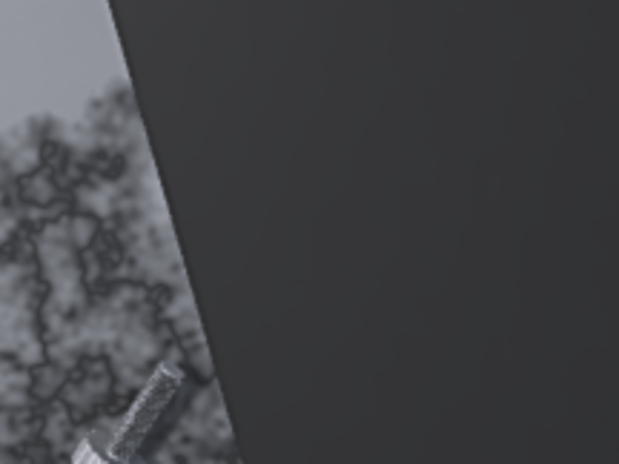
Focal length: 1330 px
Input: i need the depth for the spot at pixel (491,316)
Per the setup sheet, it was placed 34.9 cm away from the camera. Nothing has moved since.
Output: Based on your figure, 34.9 cm.
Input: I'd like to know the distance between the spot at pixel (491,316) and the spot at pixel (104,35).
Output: 12.1 cm
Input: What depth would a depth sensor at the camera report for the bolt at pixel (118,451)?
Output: The camera is 33.1 cm from the bolt at pixel (118,451).
